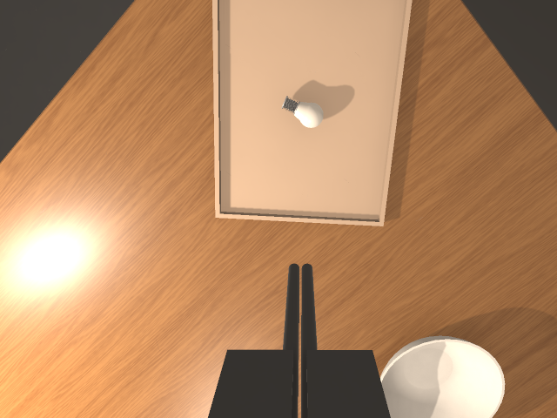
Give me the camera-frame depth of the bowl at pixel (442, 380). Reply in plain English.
Along the camera's viewing axis, the bowl at pixel (442, 380) is 45.8 cm out.
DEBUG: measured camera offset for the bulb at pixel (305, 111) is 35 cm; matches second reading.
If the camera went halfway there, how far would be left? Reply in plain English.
That would be 17.5 cm.
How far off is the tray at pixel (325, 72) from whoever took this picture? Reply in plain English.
The tray at pixel (325, 72) is at a depth of 35.9 cm.
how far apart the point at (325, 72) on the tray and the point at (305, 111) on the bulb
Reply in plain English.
The point at (325, 72) on the tray and the point at (305, 111) on the bulb are 4.7 cm apart.
